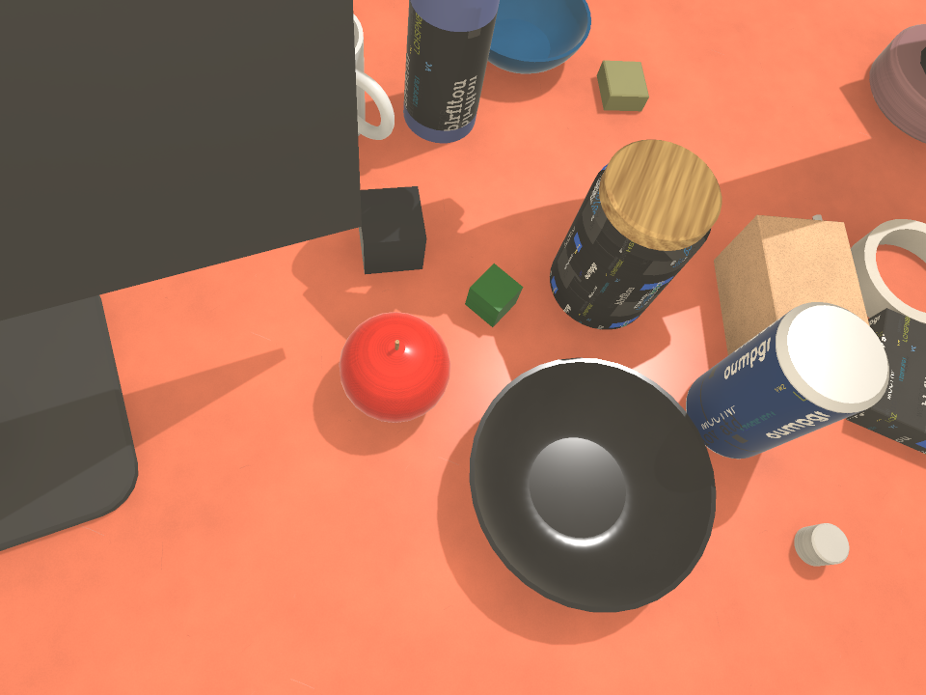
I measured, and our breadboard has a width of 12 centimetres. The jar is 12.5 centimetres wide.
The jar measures 12.5 centimetres across.
